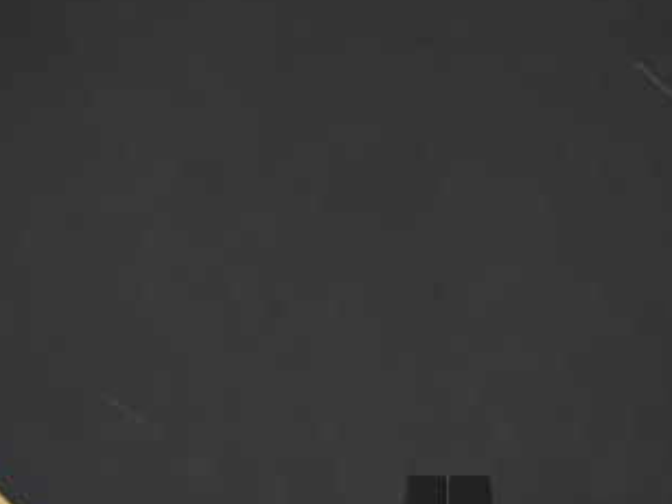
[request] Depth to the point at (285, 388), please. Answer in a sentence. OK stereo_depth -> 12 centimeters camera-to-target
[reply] The depth is 12 centimeters.
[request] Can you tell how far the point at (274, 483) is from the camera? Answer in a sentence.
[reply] The camera is 13.3 centimeters from the point at (274, 483).
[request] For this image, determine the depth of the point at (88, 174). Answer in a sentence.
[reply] It's 11.2 centimeters away.
